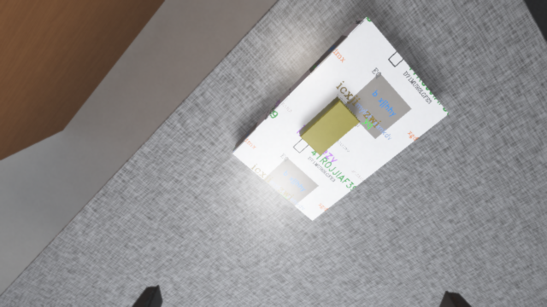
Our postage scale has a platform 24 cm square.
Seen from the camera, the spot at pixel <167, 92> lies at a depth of 125 cm.
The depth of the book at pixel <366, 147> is 36.4 cm.
